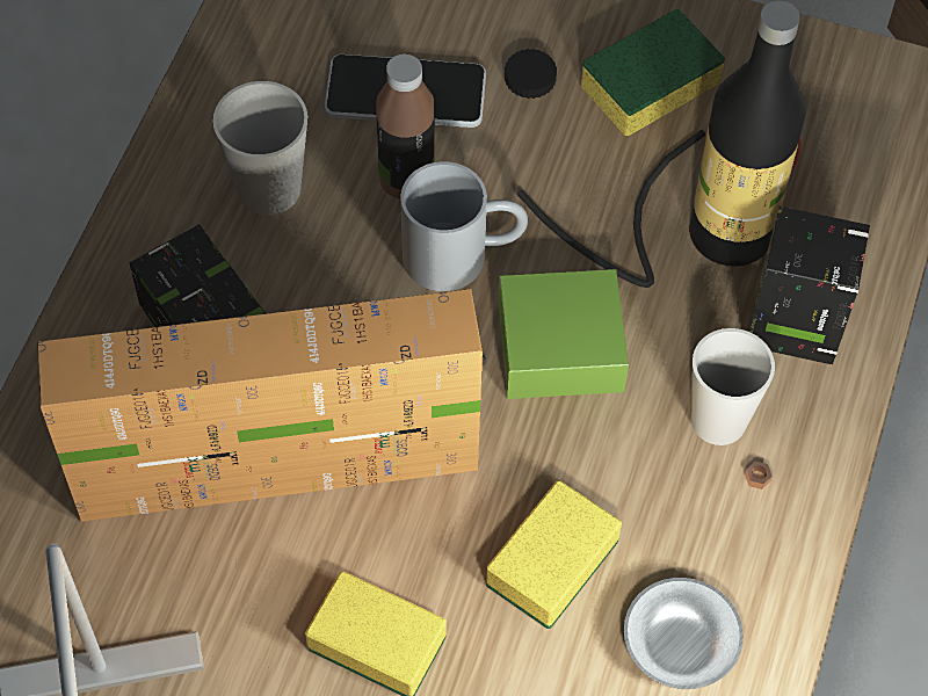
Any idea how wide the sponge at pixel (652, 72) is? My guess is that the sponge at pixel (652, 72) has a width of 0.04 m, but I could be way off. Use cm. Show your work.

Distance ≈ 187.3 cm
Opposite edges: (631, 34), (674, 108)
Apparent size = √((674 − 631)² + (108 − 34)²) = 86 px
Focal length ≈ 2020 px
Actual size = distance × apparent size / focal length = 187.3 × 86 / 2020 = 8.0 cm
